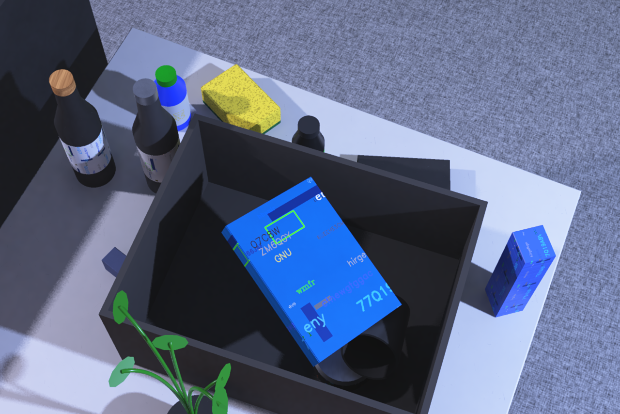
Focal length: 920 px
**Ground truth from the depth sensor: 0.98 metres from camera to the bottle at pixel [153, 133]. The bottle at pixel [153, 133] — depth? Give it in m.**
0.98 metres.

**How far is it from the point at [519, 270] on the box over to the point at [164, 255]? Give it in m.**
0.381 metres.

